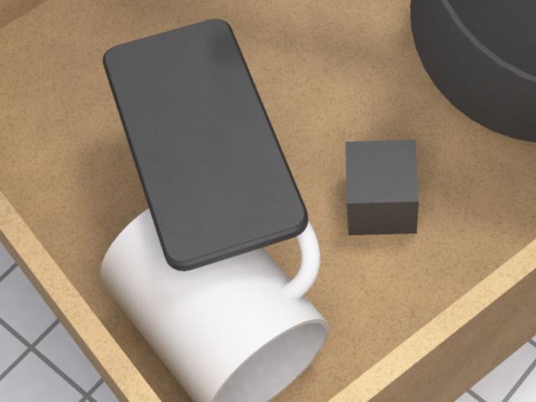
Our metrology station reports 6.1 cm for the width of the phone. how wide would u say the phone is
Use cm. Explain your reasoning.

Real size ≈ 6.1 cm (your figure)
Answer: 6.1 cm
